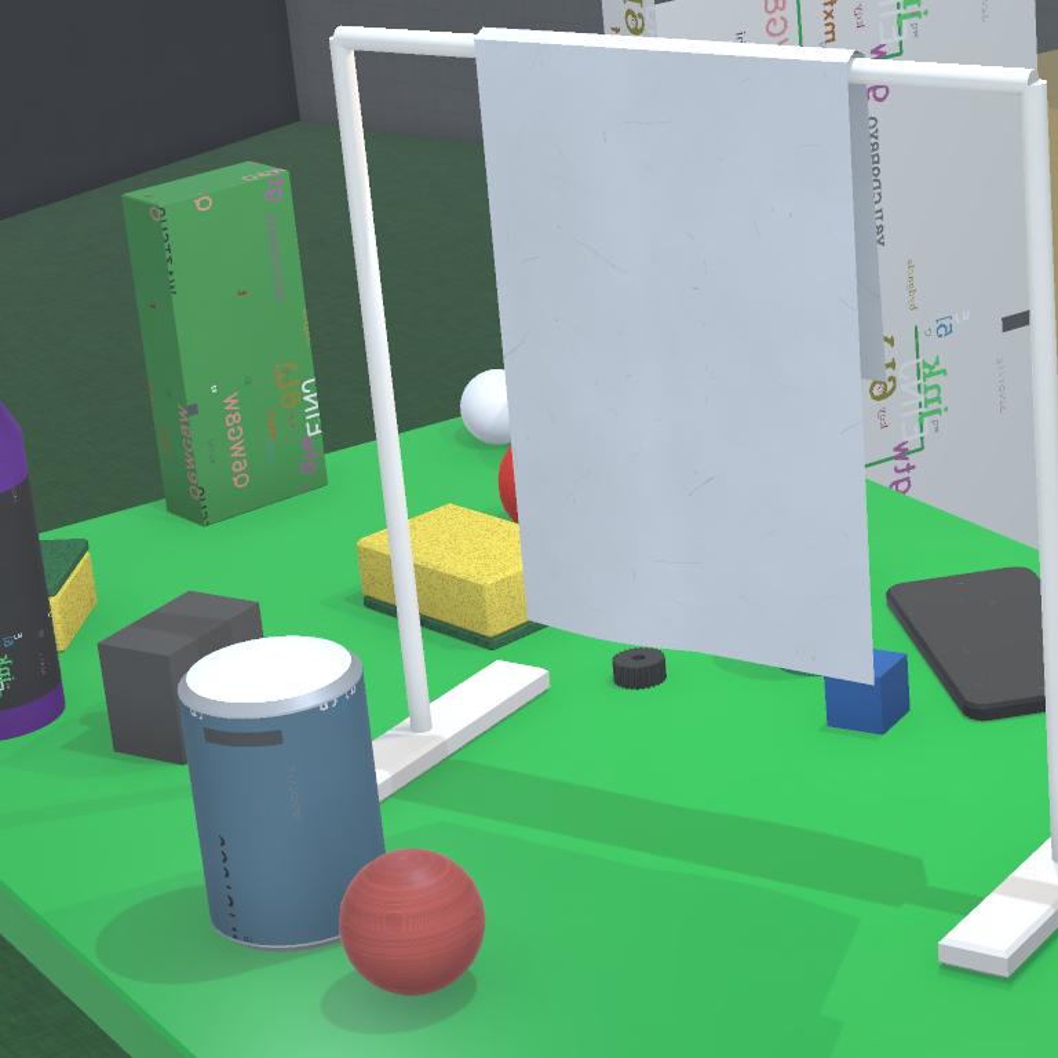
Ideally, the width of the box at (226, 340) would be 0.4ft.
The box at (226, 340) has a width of 0.3ft.
